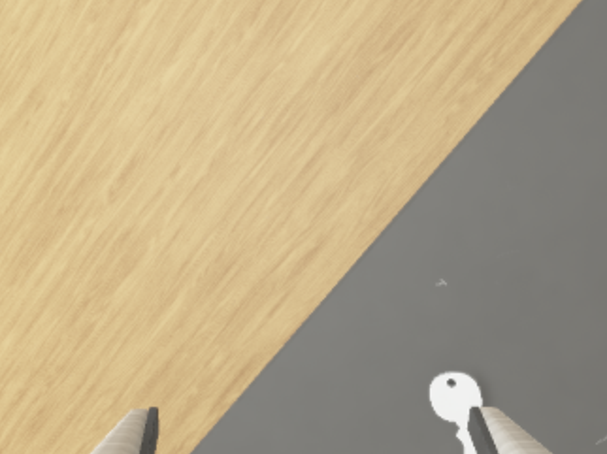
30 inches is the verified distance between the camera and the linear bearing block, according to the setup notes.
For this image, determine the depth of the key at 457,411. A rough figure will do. 12 inches.
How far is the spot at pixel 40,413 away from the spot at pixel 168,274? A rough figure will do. 17 inches.
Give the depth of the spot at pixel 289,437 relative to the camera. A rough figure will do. 13 inches.
